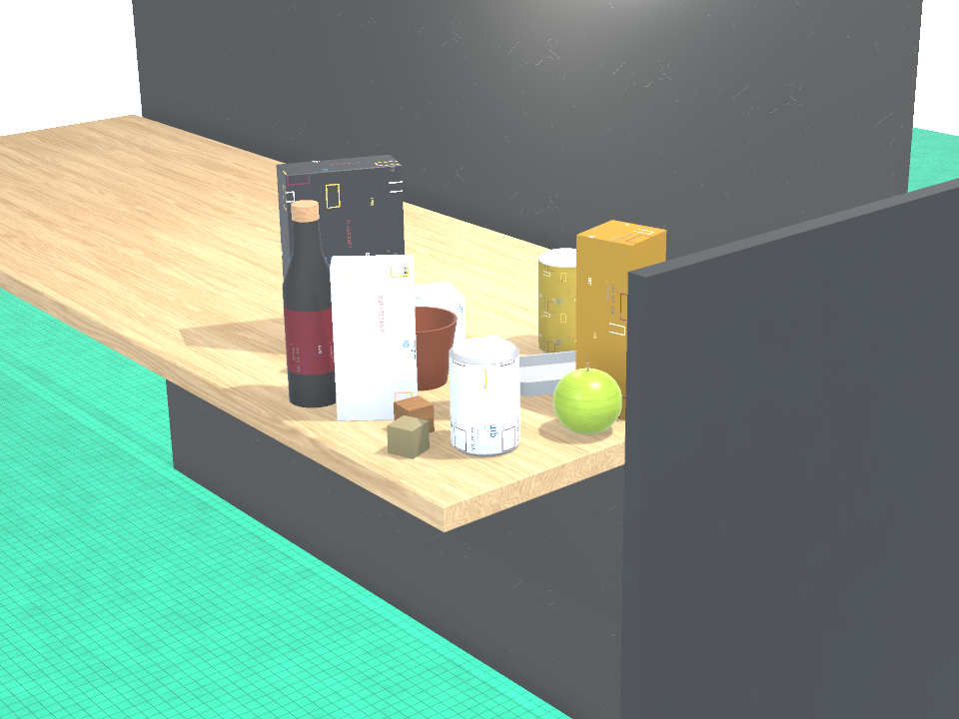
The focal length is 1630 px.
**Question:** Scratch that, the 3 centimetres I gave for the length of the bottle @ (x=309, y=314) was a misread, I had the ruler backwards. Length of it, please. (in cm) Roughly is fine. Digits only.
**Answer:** 24

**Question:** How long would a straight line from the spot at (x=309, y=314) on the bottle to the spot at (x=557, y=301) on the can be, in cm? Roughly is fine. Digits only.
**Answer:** 32

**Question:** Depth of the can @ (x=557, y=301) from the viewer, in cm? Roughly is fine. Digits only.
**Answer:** 196

